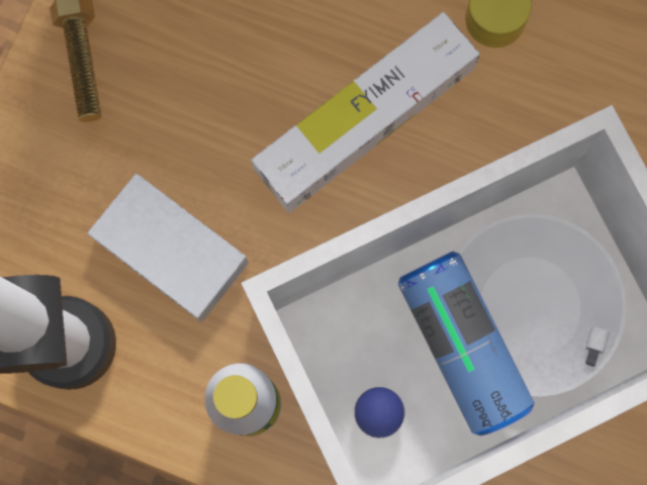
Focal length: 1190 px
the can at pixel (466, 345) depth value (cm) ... 88
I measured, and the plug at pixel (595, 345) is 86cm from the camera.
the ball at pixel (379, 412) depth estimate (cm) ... 84
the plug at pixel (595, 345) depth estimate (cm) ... 86
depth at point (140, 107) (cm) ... 93
